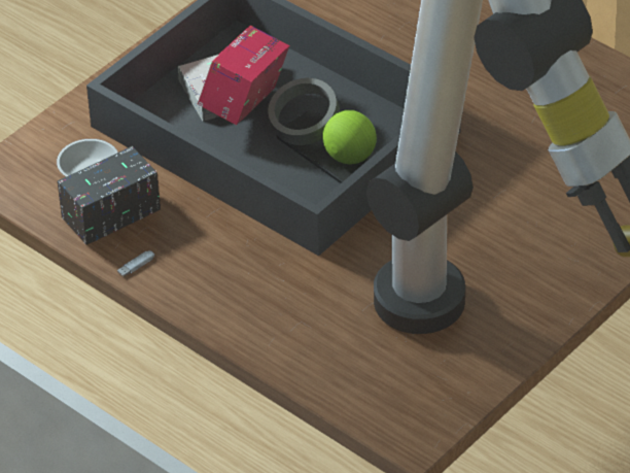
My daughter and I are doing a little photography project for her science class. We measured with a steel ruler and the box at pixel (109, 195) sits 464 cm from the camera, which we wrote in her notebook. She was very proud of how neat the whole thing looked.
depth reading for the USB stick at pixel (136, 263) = 463 cm
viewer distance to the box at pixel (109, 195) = 464 cm
